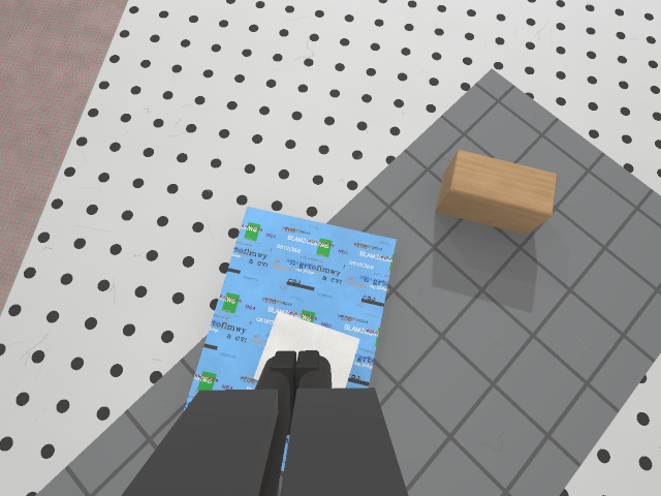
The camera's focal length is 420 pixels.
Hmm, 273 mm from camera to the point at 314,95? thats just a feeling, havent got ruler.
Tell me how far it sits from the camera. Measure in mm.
approximately 400 mm
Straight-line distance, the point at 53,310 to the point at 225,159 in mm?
approximately 187 mm
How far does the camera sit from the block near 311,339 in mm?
approximately 259 mm
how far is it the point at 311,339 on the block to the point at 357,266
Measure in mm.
approximately 97 mm
